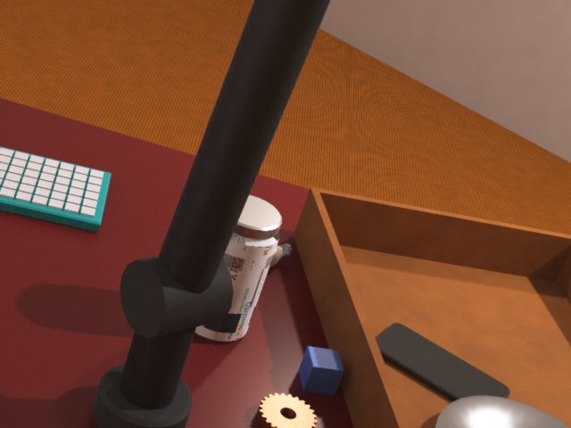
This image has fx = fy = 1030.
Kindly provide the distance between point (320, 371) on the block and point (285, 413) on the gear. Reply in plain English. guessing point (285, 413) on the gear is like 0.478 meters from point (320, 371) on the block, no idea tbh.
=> Straight-line distance, point (320, 371) on the block to point (285, 413) on the gear: 0.063 meters.
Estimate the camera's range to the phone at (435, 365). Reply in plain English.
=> The distance from the camera to the phone at (435, 365) is 1.169 meters.
